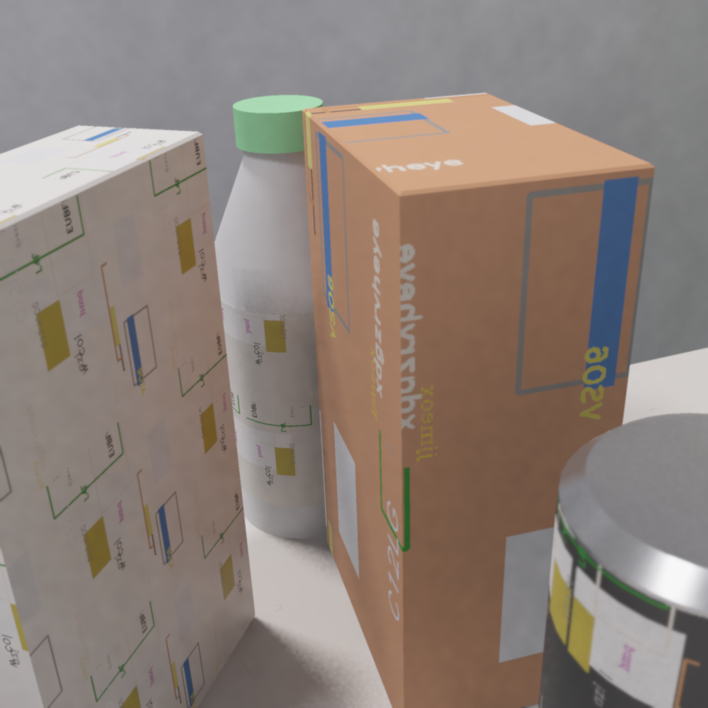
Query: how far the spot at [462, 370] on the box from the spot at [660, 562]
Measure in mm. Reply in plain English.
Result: It comes to 87 mm.
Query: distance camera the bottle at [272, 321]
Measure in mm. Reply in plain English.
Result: It's 299 mm away.
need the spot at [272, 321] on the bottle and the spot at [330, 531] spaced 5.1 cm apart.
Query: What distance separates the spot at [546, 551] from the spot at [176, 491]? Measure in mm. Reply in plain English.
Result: Around 102 mm.
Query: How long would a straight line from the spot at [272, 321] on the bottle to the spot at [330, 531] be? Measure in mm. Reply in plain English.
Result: Roughly 85 mm in a straight line.
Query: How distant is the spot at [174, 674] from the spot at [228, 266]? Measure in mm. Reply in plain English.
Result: Close to 131 mm.
